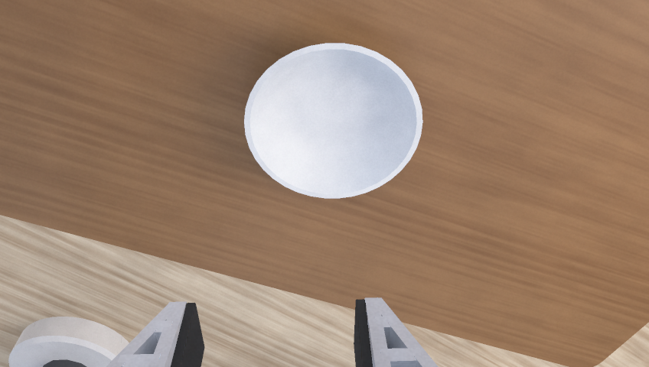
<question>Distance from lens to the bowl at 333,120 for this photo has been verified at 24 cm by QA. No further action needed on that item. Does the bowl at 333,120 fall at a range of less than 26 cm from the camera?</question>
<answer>Yep</answer>
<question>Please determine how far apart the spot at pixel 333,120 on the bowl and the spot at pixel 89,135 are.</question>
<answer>It comes to 12 cm.</answer>
